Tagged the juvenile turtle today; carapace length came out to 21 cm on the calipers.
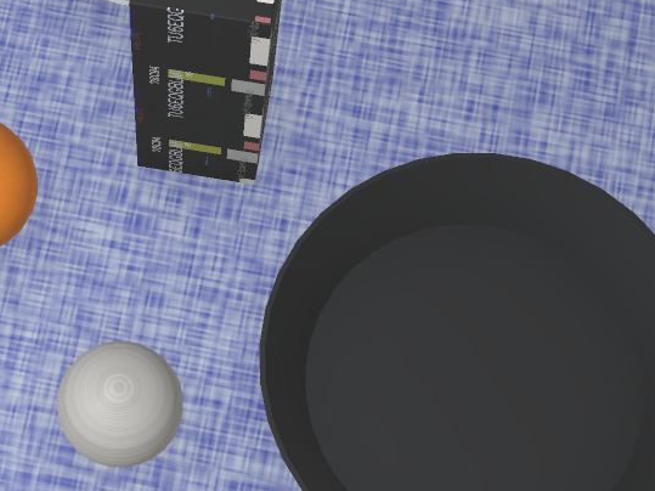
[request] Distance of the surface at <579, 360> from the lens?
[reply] About 107.5 cm
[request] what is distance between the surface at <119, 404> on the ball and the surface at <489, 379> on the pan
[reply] About 21.2 cm
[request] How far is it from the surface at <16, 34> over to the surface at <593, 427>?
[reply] About 39.8 cm
